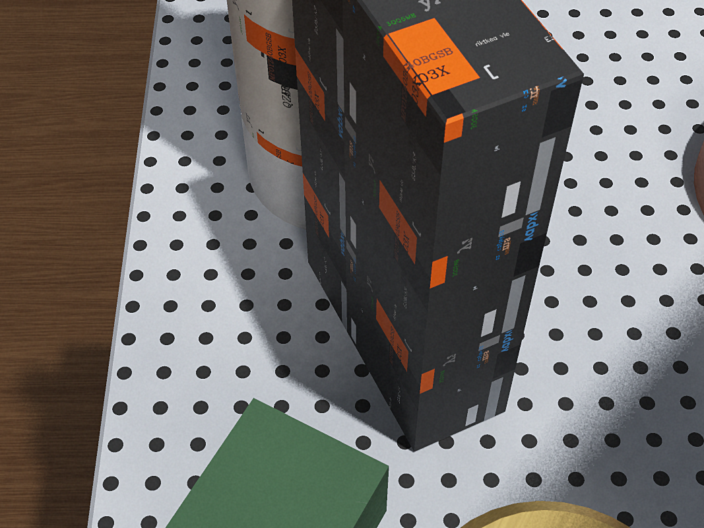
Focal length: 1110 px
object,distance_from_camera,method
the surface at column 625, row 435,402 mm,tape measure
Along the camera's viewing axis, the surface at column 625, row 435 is 402 mm out.
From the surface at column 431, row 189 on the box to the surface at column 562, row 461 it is 155 mm.
